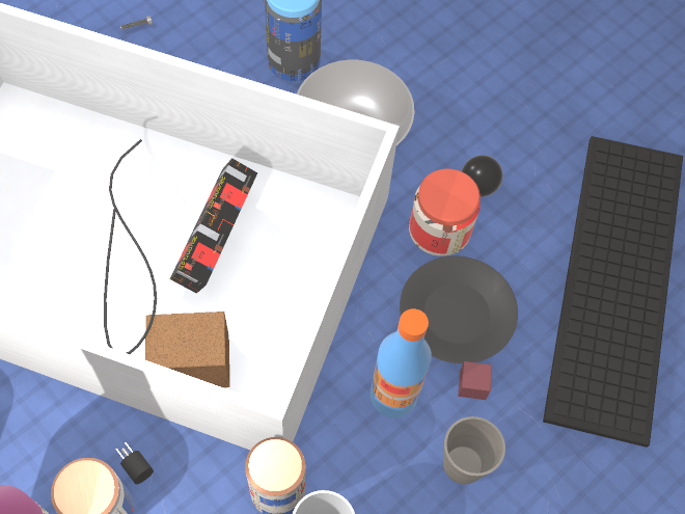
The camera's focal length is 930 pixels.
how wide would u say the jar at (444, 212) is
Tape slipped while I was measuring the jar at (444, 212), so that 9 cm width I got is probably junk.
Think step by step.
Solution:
Depth ~ 119.0 cm
Endpoints: (414, 202), (475, 222)
Apparent size = sqrt((475 - 414)**2 + (222 - 202)**2) = 64 px
True size = depth * apparent size / focal length = 119.0 * 64 / 930 = 8.2 cm
